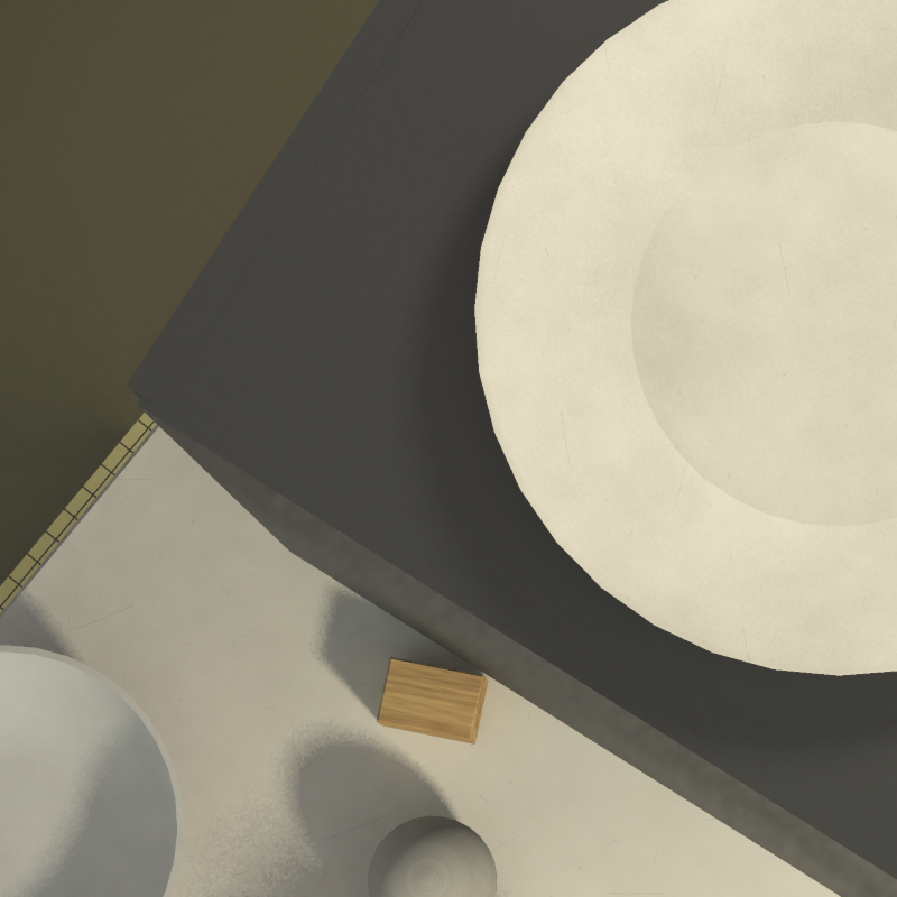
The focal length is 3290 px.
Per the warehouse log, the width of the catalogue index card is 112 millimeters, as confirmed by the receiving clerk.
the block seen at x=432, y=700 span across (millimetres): 30
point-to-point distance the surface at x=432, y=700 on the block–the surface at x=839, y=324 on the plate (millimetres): 429
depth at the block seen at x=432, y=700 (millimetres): 1456
